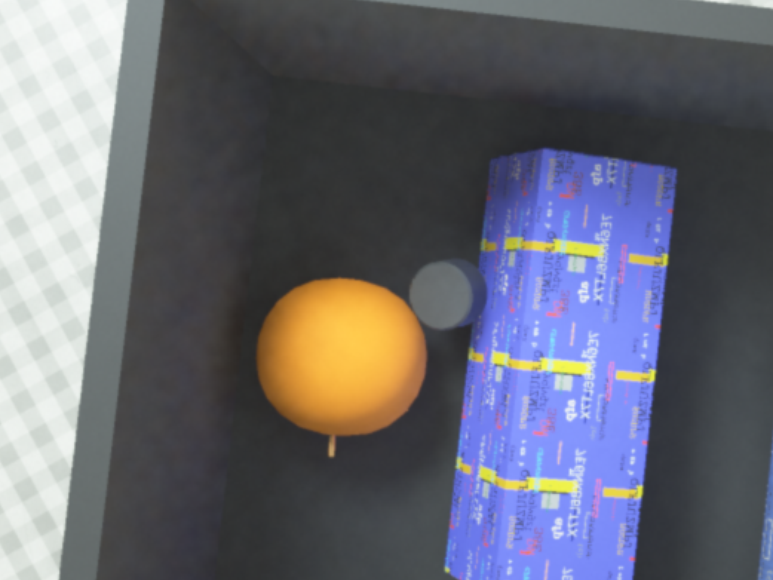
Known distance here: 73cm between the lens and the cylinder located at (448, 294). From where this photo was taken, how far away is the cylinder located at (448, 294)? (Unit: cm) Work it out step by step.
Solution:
Depth = 73.0 cm (as stated)
No estimate is needed, so the answer is 73.0 cm.
